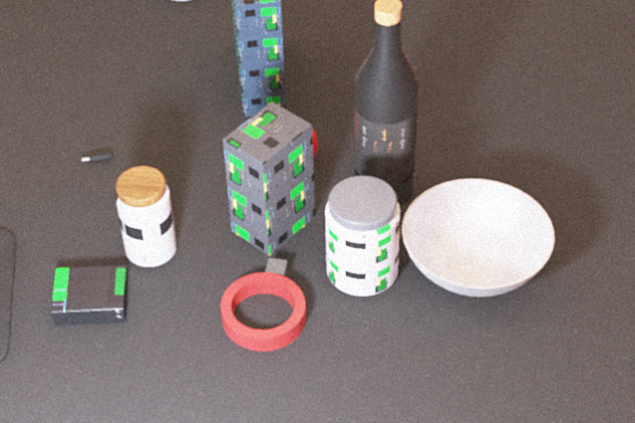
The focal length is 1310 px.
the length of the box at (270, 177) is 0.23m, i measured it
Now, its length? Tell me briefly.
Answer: 0.23m.
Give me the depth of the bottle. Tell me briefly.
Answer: 1.89m.
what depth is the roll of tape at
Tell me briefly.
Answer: That's 1.86m.
